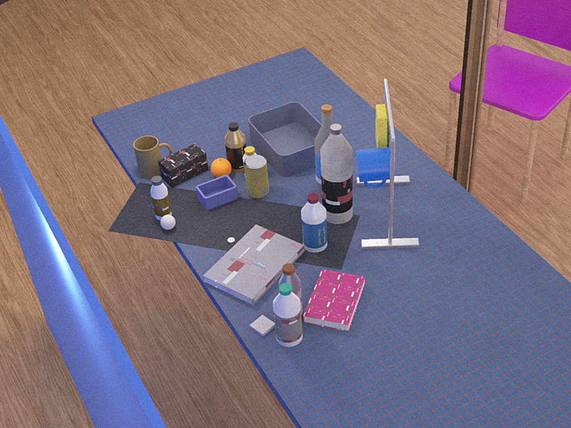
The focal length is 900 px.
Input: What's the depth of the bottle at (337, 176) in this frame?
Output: 8.1 feet.
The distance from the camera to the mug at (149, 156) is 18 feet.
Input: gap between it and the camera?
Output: 18 feet.
